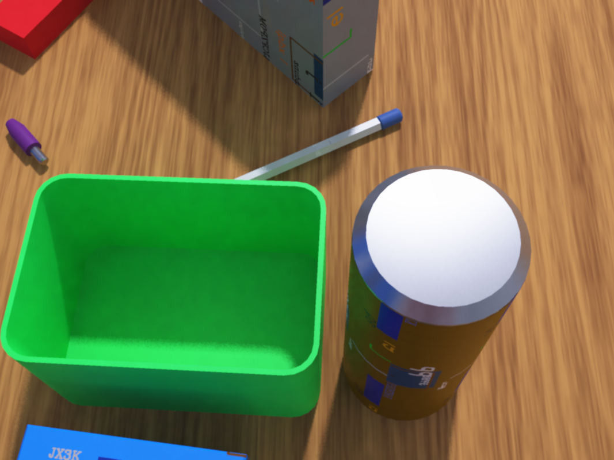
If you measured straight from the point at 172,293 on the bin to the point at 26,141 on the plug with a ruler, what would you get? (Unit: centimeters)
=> ~11.9 centimetres
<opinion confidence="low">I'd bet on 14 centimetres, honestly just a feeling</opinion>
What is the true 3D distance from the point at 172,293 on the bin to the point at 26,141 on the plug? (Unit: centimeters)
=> ~11.9 centimetres
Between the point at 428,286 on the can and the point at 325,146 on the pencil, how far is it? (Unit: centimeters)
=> ~18.4 centimetres
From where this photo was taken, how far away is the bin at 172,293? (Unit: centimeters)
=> ~35.2 centimetres
